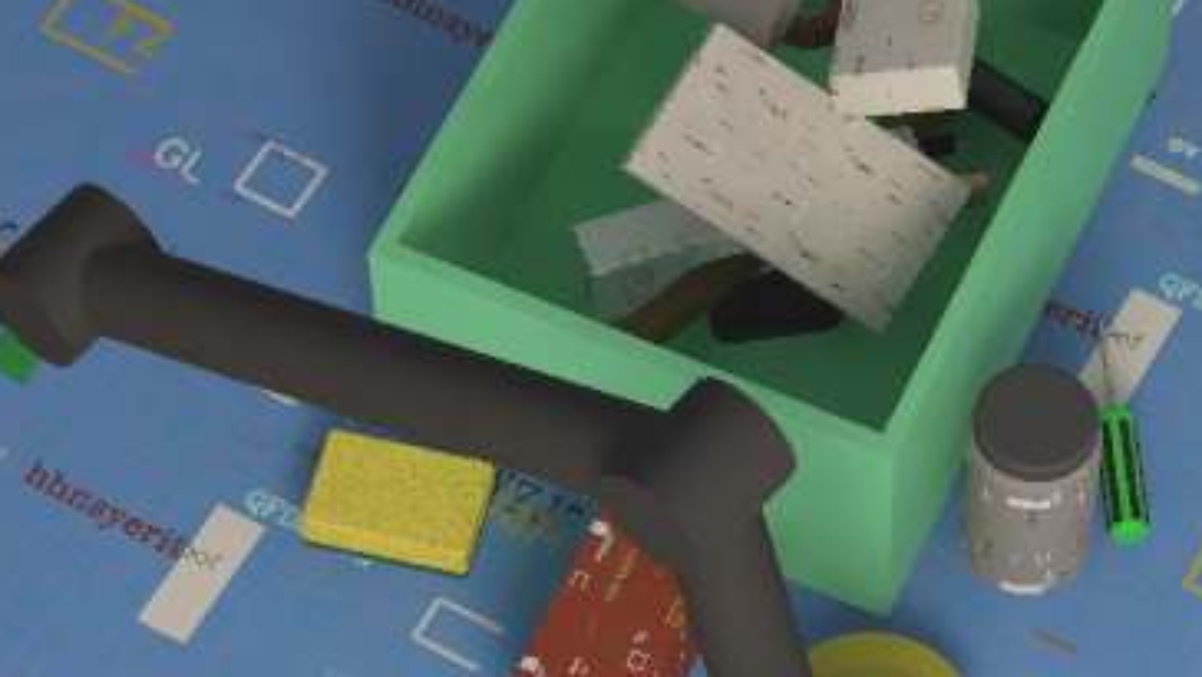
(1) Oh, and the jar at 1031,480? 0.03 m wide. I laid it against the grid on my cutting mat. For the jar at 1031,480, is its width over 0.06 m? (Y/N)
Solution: N
